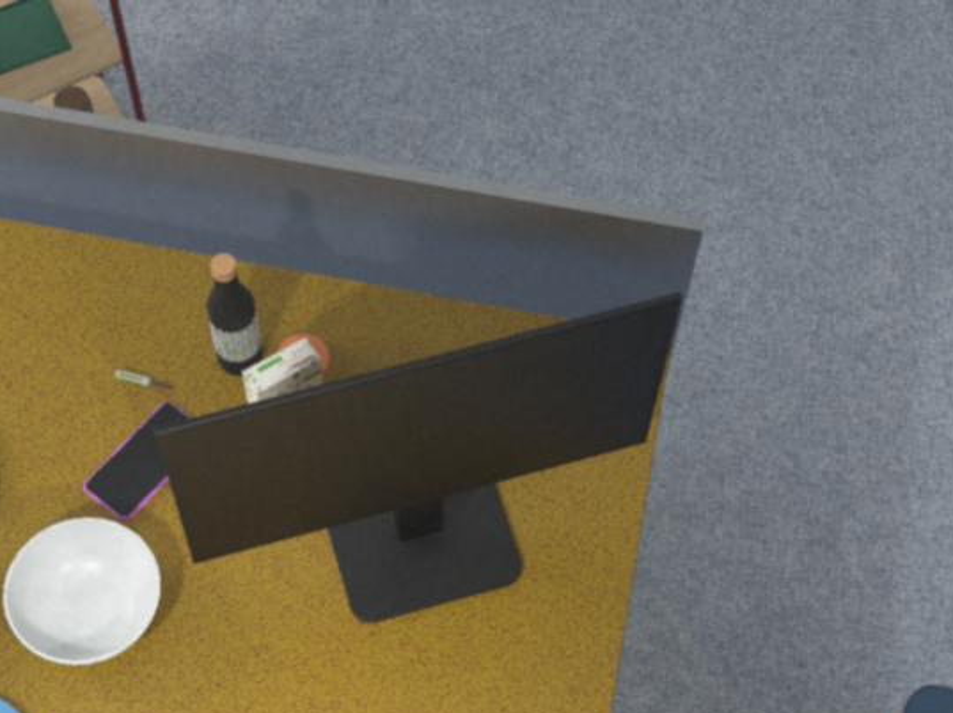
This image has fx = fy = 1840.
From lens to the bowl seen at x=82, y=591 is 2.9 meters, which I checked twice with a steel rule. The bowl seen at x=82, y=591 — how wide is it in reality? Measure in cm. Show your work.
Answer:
Distance ~ 290.0 cm (as stated)
Endpoints: (27, 646), (137, 535)
Size in pixels = sqrt((137 - 27)**2 + (646 - 535)**2) = 156 px
Real size = distance * size in pixels / focal length = 290.0 * 156 / 1840 = 24.6 cm
